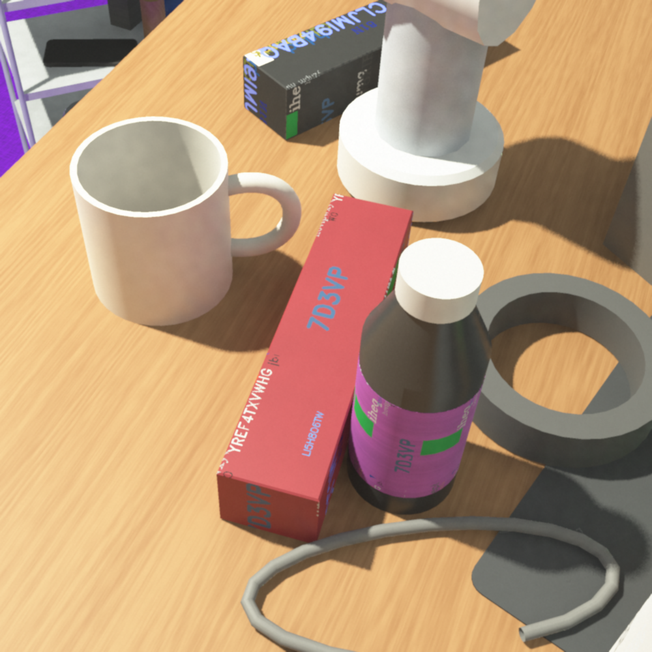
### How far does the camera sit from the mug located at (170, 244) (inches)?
16.9 inches

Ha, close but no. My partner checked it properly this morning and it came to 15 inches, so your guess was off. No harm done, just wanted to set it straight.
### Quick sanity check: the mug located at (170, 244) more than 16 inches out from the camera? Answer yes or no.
no

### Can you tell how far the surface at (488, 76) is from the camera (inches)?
22 inches

